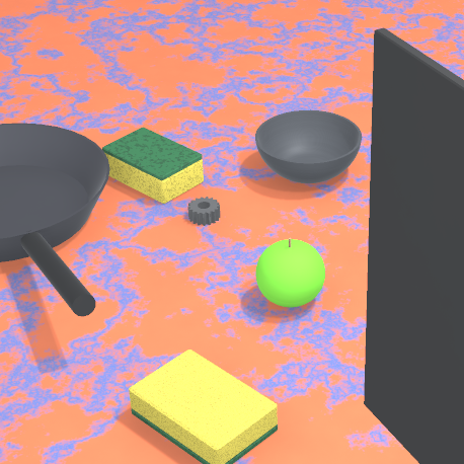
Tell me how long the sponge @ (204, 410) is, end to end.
0.115 m
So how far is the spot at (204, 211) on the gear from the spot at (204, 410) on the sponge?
0.332 m
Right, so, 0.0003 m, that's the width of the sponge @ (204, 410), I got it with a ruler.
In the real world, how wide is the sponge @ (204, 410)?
About 0.078 m, going by the photo. Is 0.0003 m a typo?
